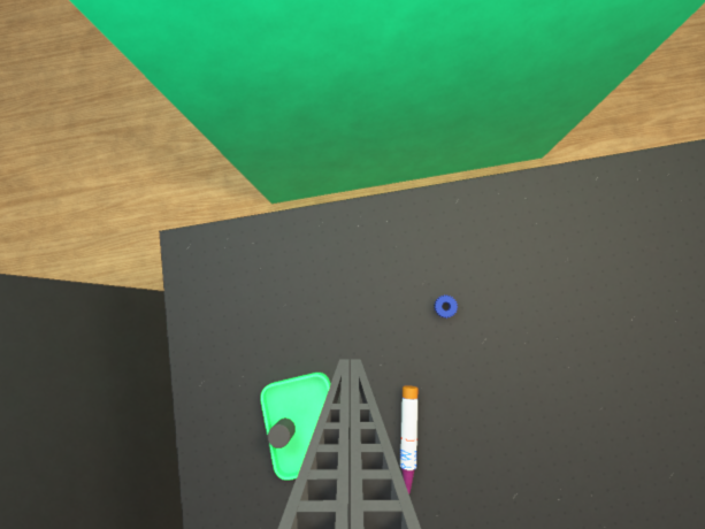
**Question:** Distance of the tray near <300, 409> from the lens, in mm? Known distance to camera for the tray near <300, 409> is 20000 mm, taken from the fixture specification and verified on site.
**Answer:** Roughly 460 mm. The 20000 mm figure must have the wrong number or unit.

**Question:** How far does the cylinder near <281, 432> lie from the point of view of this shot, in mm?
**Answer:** I'd say 428 mm.

